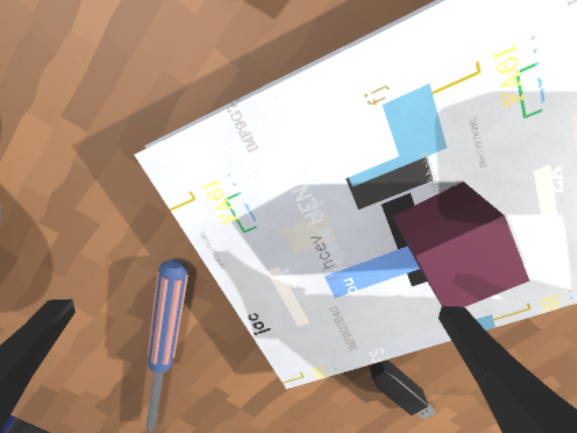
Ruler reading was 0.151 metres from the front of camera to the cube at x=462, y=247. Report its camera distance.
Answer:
0.151 metres.
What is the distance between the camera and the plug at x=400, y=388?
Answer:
0.241 metres.
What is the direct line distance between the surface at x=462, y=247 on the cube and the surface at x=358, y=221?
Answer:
0.049 metres.
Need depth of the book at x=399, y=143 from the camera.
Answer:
0.168 metres.
